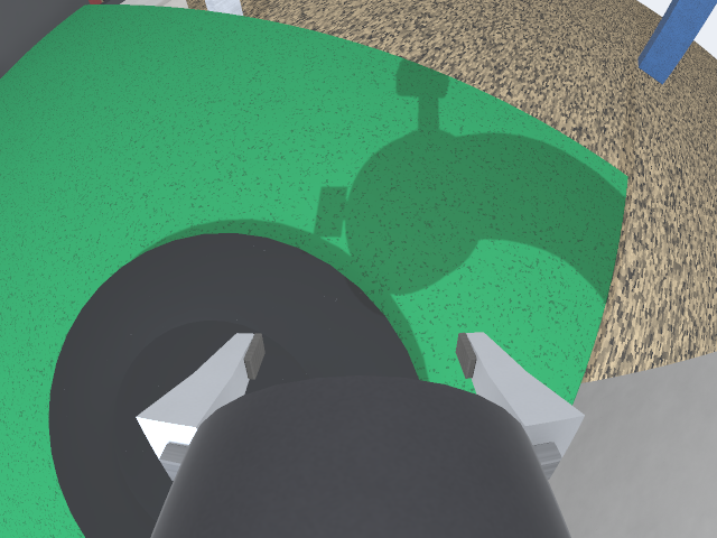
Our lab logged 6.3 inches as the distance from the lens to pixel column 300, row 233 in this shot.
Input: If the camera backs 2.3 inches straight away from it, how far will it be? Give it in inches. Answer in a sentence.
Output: It works out to 8.6 inches.
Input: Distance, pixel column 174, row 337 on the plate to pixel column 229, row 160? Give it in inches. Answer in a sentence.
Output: The distance from pixel column 174, row 337 on the plate to pixel column 229, row 160 is 3.8 inches.
